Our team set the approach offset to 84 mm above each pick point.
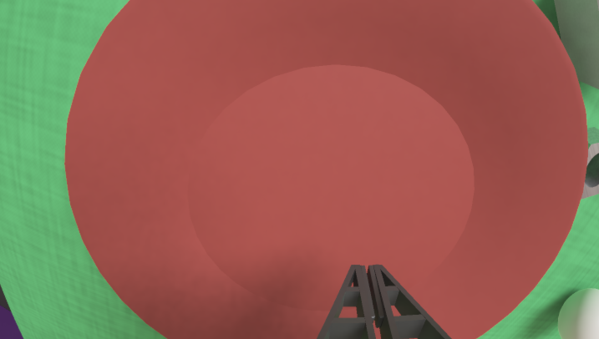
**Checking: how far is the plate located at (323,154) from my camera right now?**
113 mm.

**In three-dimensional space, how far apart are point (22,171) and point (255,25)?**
131 mm.

